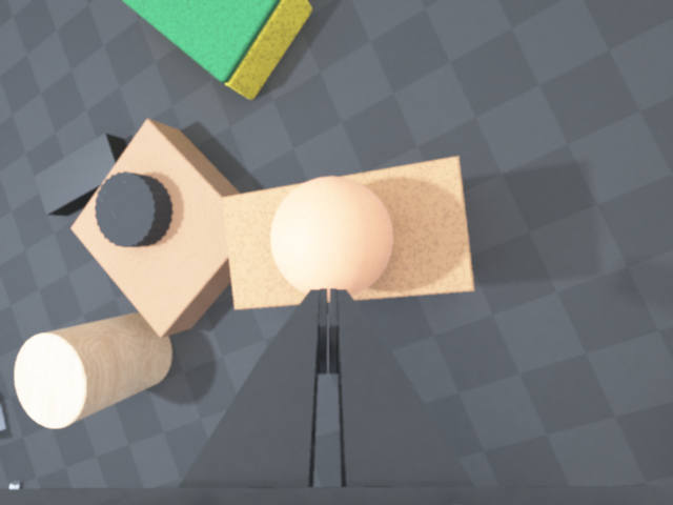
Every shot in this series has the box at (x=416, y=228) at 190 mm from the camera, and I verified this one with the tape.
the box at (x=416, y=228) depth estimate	190 mm.
